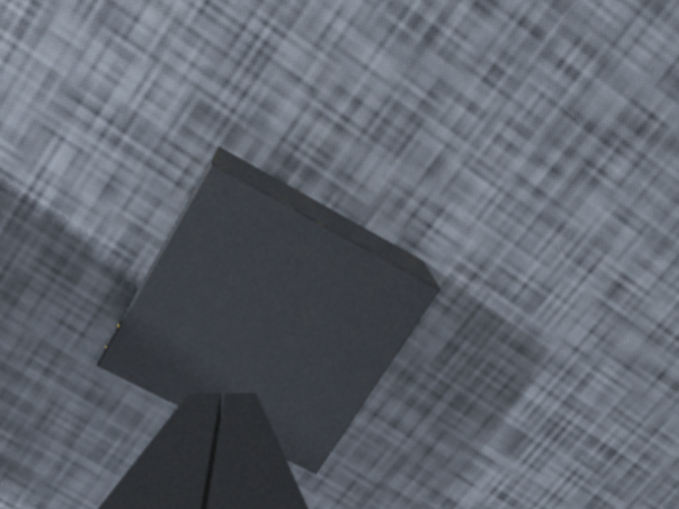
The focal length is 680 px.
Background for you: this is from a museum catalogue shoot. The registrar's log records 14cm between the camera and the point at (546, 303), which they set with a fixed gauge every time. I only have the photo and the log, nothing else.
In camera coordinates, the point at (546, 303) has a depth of 14cm.
